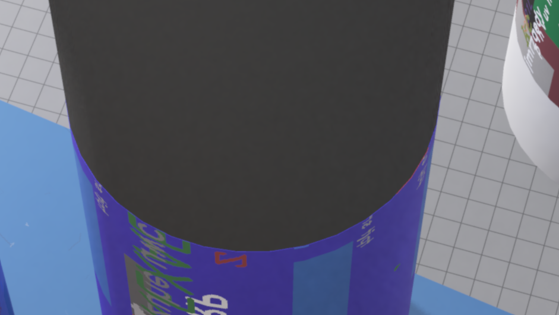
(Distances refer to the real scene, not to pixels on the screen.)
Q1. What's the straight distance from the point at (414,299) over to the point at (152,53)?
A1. 248 mm

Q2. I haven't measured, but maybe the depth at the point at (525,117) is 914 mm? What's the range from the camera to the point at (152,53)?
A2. 386 mm

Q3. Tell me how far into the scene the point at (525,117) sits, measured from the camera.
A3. 630 mm

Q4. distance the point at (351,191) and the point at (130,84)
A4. 63 mm

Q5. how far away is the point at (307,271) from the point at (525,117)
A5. 185 mm

